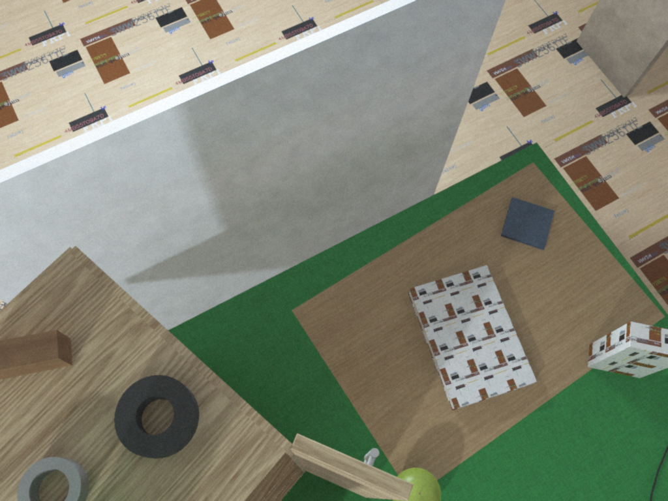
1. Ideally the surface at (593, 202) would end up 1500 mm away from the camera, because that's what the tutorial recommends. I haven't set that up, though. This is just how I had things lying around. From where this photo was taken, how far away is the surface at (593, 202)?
2036 mm
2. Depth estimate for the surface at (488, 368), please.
1123 mm
